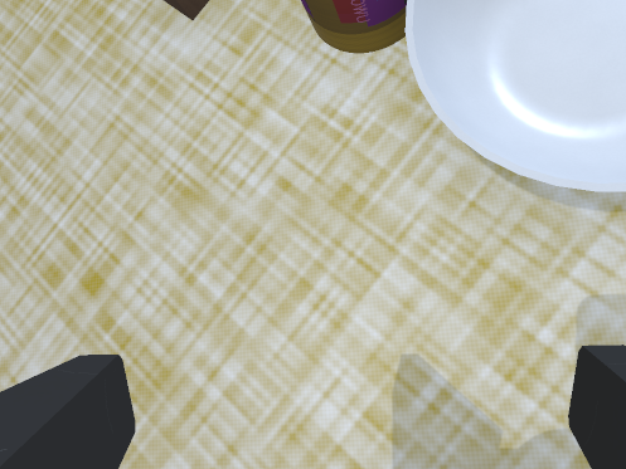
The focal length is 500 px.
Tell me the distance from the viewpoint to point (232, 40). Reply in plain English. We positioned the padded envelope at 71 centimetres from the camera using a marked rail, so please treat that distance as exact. The distance from the camera to point (232, 40) is 27.1 centimetres.
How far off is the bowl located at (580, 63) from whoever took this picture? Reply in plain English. The distance between the lens and the bowl located at (580, 63) is 21 centimetres.
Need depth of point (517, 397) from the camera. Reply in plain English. Along the camera's viewing axis, point (517, 397) is 18.9 centimetres out.
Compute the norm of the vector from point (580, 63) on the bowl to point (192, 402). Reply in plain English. Measured point to point, point (580, 63) on the bowl and point (192, 402) are 22.5 centimetres apart.
